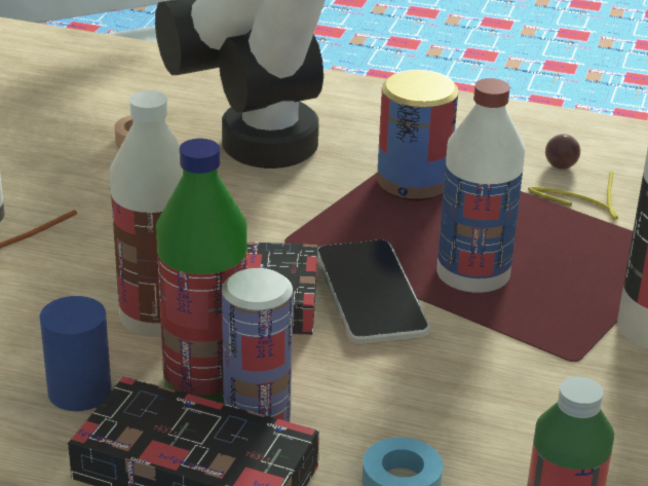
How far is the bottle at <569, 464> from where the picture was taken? About 101.7 cm.
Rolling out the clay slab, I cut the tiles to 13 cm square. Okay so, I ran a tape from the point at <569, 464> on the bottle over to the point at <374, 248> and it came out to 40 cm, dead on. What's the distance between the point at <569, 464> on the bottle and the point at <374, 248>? 40 cm.
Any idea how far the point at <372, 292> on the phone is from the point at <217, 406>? About 23.8 cm.
